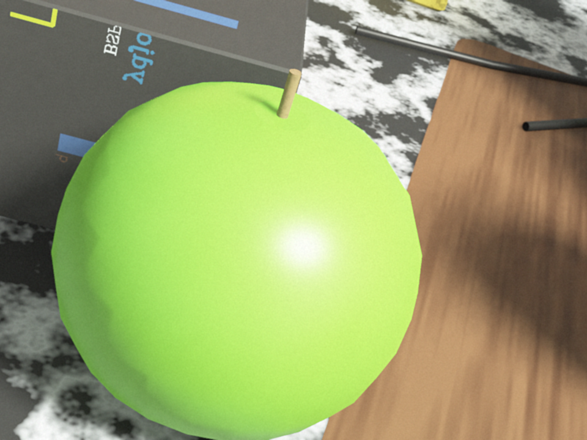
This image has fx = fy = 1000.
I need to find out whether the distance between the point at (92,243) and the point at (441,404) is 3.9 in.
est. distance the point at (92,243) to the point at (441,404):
4.4 in
